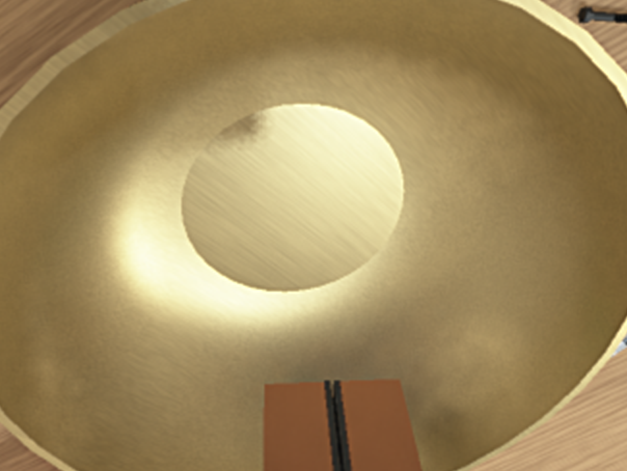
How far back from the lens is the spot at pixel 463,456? Approximately 23.5 cm
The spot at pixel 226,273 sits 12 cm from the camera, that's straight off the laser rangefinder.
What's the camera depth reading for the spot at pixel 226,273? 12 cm
